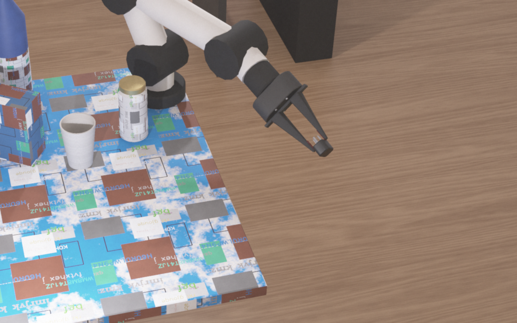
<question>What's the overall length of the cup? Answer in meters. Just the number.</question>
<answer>0.12</answer>
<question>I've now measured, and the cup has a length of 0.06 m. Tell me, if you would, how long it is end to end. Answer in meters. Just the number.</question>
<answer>0.06</answer>
